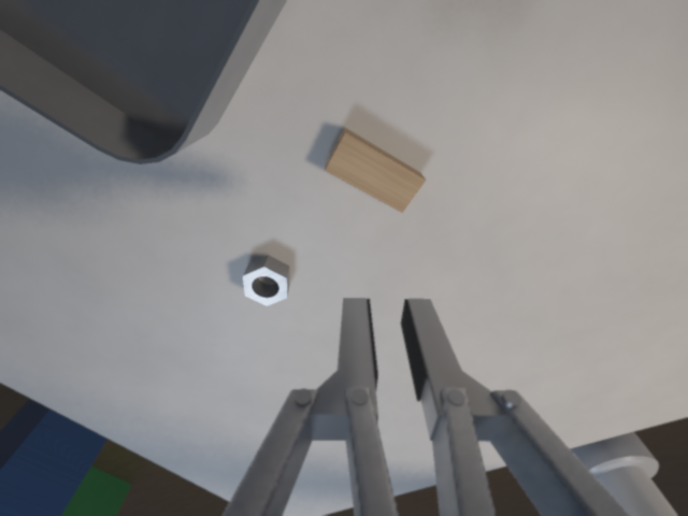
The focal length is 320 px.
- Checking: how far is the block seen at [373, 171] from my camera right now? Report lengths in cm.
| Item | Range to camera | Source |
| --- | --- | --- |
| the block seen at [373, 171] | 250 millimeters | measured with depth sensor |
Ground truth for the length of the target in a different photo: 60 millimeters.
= 25
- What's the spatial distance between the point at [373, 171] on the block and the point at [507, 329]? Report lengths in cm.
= 26
